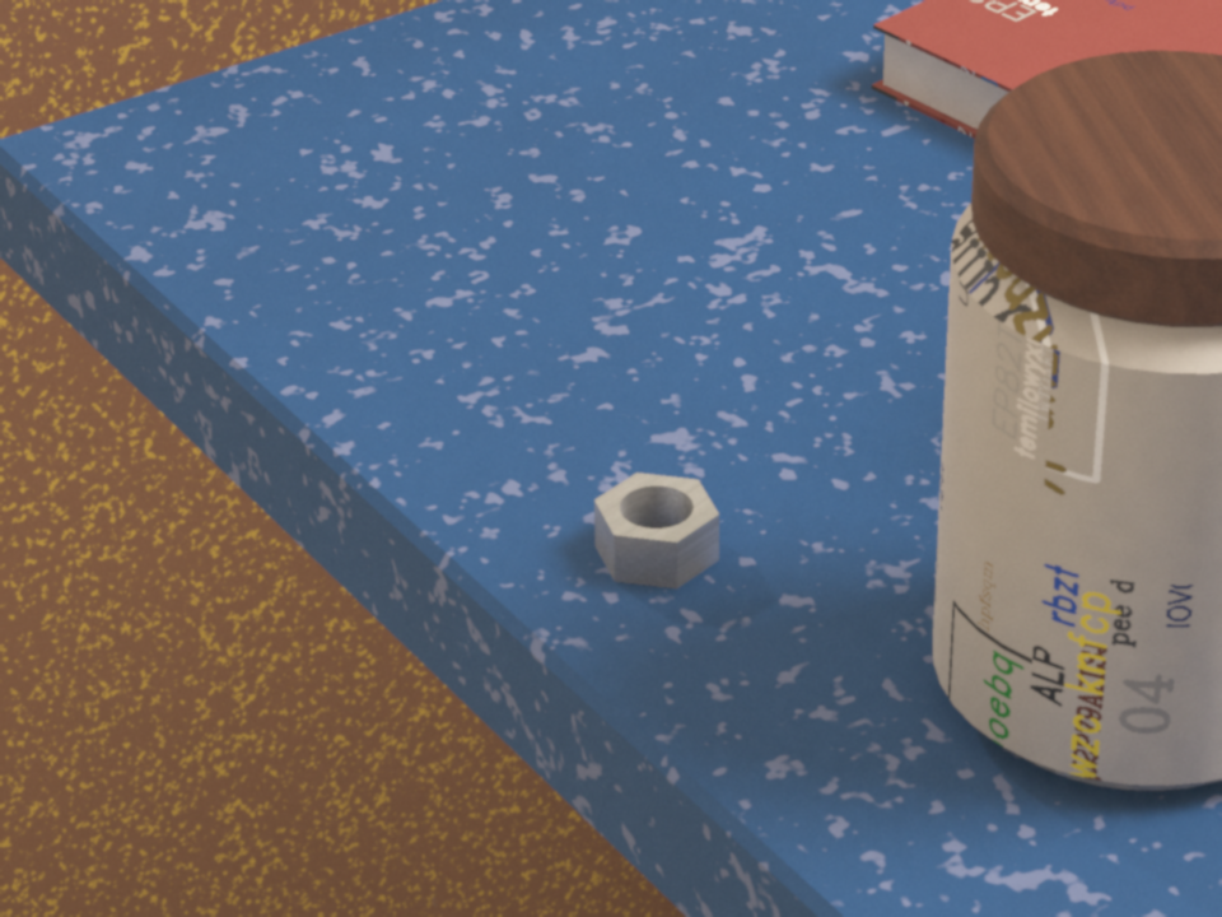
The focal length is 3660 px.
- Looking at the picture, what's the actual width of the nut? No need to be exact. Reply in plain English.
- It's about 2 centimeters across.
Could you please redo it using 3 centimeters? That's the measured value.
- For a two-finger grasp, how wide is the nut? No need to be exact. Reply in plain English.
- 3 centimeters
